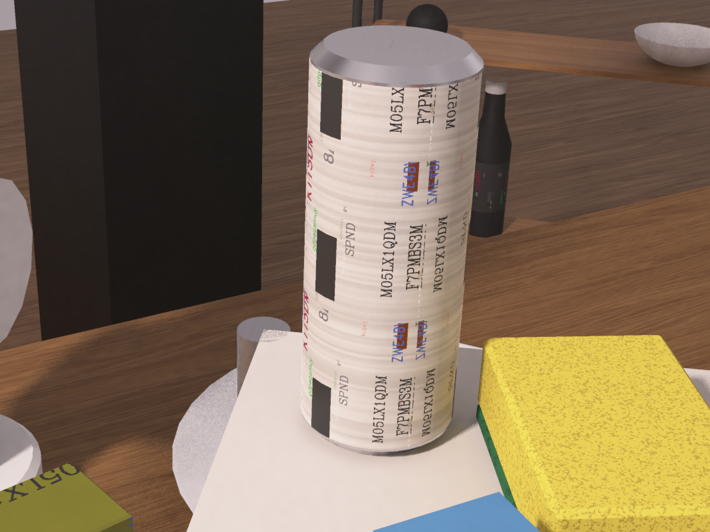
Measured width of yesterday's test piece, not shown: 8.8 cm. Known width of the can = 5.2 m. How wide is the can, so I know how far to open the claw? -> Roughly 5.2 cm. The 5.2 m figure must have the wrong number or unit.
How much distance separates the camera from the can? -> I'd say 37 cm.
